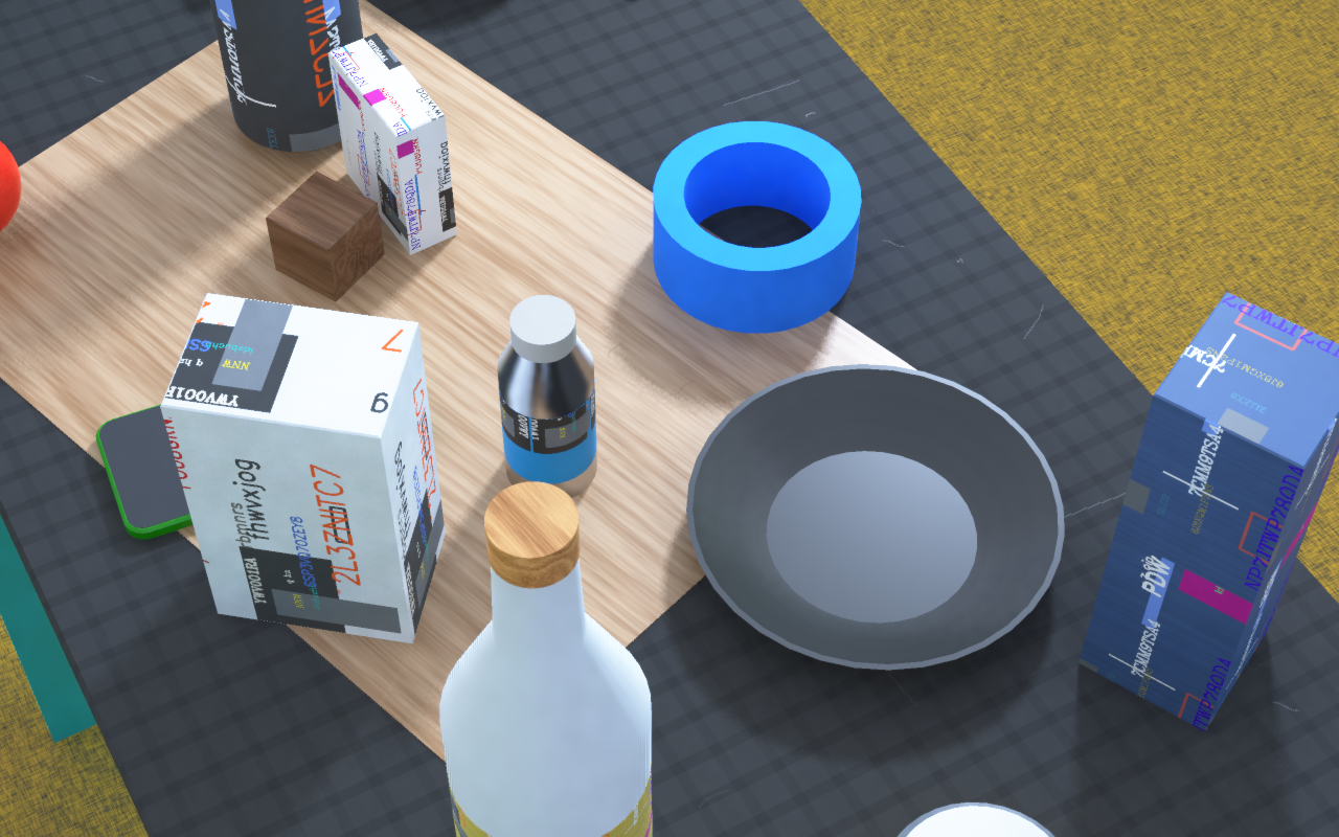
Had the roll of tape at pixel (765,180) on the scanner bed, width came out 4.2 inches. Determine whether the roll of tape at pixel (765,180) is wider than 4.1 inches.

Yes

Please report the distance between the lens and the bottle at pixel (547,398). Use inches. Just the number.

41

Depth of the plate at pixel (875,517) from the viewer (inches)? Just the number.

43

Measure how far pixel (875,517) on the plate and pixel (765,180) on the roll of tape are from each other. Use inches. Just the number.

8.7

